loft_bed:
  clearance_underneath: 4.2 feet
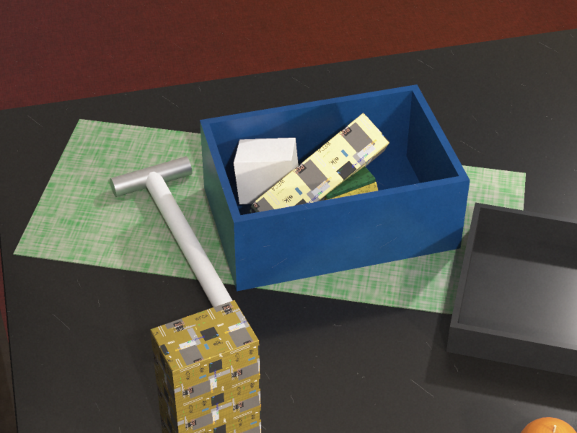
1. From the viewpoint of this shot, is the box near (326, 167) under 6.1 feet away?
Yes.
